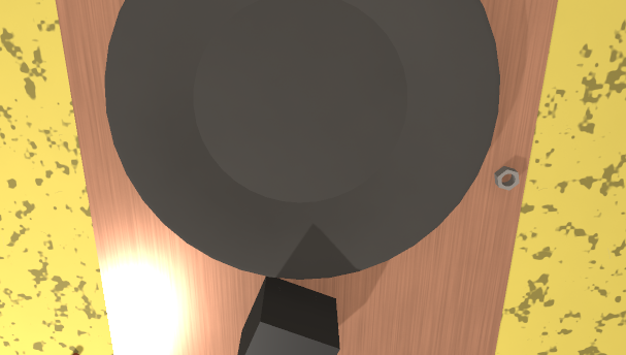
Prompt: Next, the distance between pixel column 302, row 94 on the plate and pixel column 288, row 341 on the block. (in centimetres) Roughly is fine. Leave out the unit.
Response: 15

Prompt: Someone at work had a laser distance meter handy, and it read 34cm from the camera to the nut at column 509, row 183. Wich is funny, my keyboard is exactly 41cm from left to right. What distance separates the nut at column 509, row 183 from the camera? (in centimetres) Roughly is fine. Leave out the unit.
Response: 34

